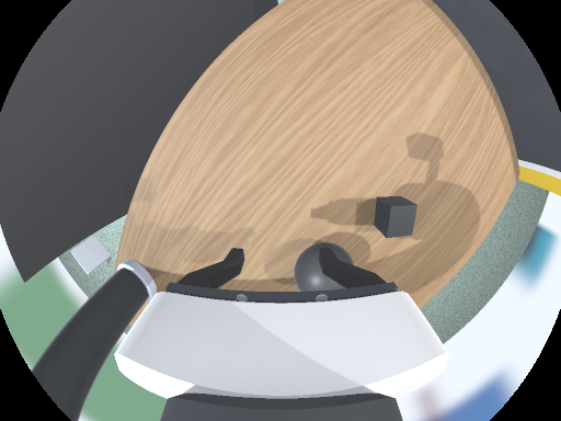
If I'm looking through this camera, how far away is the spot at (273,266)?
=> ~0.231 m
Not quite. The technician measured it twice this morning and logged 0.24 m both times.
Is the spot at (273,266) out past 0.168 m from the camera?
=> yes
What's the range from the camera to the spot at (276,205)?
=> ~0.211 m
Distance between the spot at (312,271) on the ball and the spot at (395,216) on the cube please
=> ~0.104 m
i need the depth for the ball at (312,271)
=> ~0.171 m
